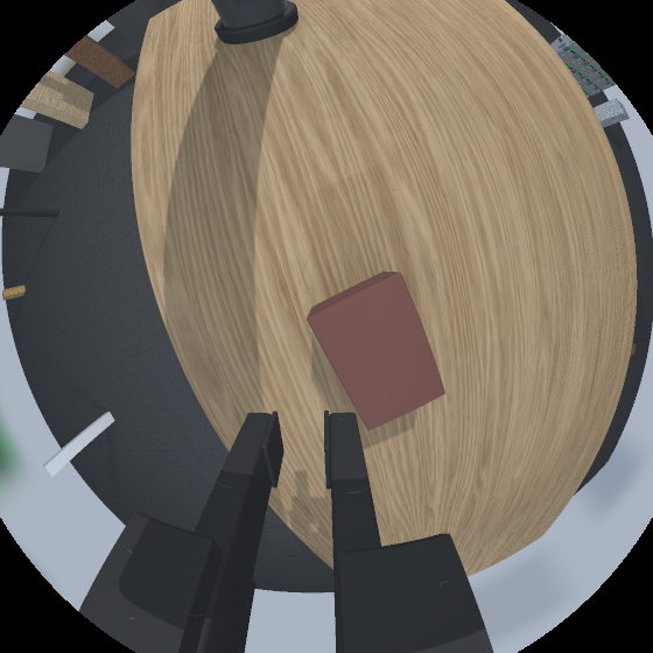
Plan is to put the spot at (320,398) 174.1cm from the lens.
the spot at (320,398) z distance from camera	18.3cm
